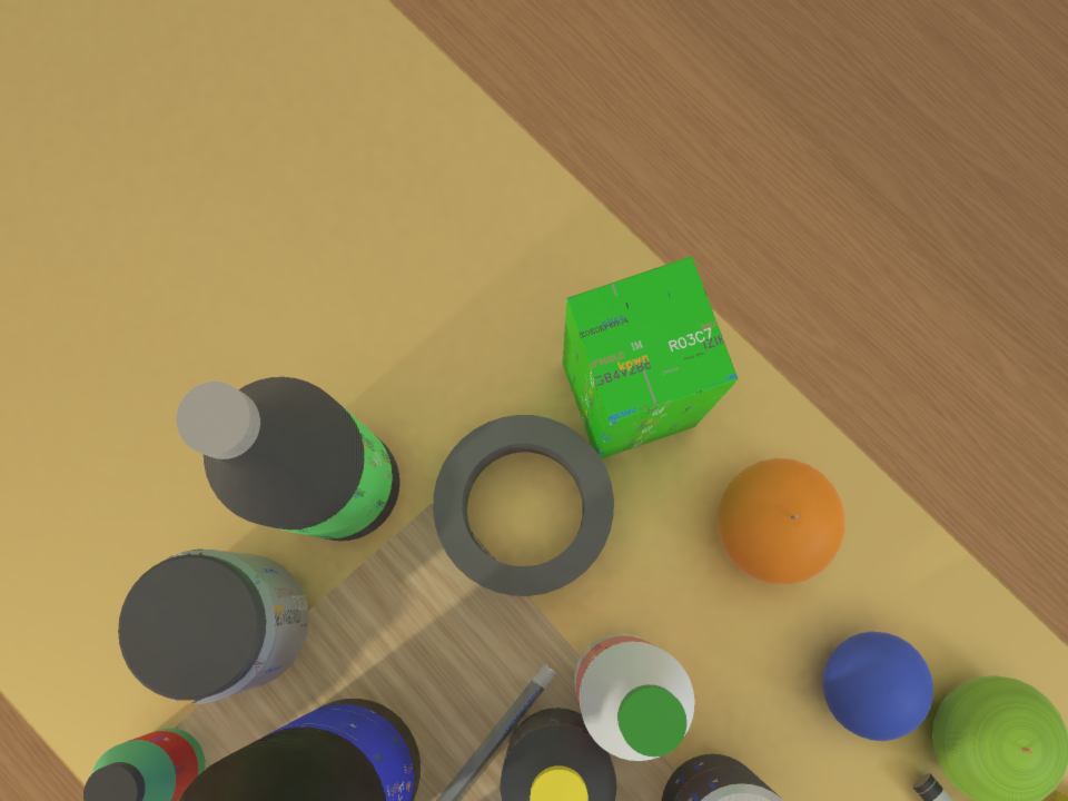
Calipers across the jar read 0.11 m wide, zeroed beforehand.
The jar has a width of 0.11 m.
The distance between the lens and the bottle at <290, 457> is 0.704 m.
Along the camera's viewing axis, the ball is 0.89 m out.
